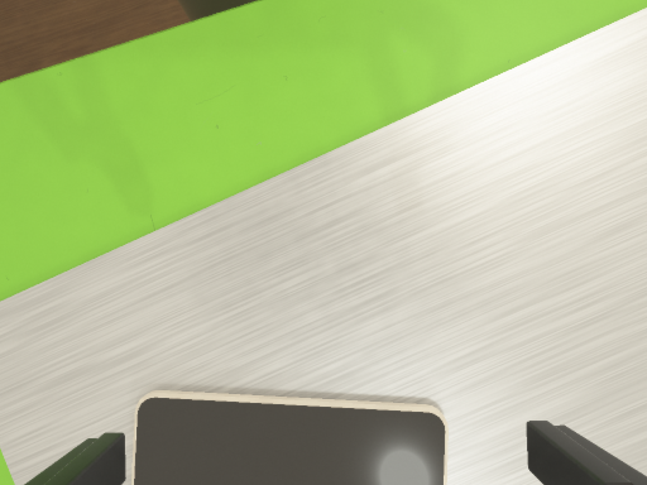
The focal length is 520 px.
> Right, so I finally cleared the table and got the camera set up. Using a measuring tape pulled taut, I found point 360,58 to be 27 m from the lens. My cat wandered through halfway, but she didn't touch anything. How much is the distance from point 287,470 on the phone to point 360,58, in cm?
21.2 centimeters.
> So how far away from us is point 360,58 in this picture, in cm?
I think there's been a mix-up: it looks like 27 centimeters, not 27 m.
